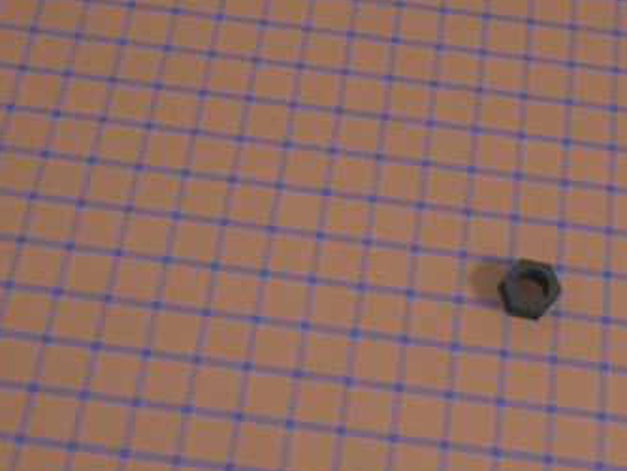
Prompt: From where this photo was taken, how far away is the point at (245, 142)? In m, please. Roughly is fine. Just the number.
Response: 0.36

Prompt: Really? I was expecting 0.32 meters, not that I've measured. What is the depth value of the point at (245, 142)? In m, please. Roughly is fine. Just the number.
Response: 0.36

